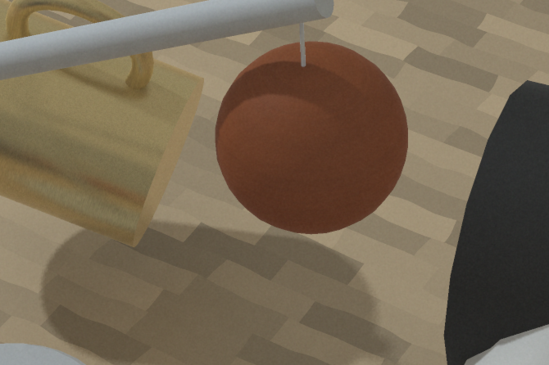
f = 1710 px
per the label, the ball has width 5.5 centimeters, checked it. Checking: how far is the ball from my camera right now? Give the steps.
Actual size = 5.5 cm (from the question)
Edges: (215, 137), (407, 137)
Apparent size = 407 − 215 = 192 px
Depth = focal length × actual size / apparent size = 1710 × 5.5 / 192 = 49.0 cm
